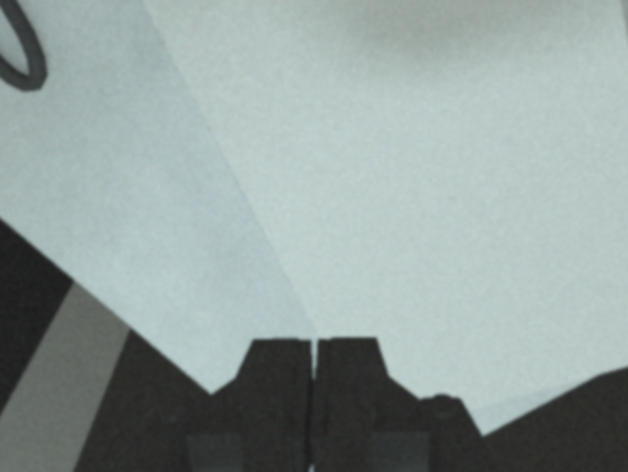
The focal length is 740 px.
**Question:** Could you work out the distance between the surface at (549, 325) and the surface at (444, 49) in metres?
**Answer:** 0.111 m.

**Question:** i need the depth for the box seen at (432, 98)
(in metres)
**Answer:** 0.219 m.

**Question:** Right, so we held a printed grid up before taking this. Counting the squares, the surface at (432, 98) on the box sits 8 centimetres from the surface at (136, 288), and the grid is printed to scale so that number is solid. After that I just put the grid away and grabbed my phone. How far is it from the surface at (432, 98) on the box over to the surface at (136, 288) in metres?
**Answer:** 0.08 m.

